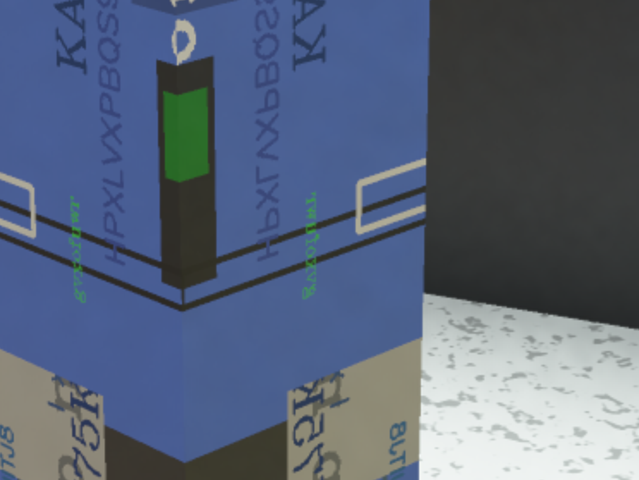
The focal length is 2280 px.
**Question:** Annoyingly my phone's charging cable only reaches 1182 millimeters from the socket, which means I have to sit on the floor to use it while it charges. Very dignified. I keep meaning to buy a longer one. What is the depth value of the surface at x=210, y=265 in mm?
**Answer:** 278 millimeters

